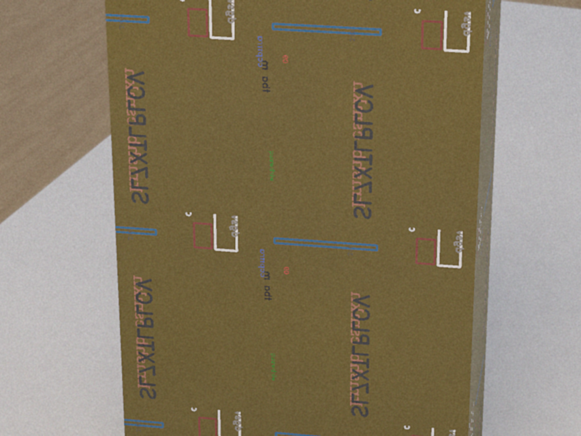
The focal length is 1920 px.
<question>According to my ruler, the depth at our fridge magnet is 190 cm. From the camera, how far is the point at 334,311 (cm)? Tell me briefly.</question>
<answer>50.9 cm, roughly.</answer>
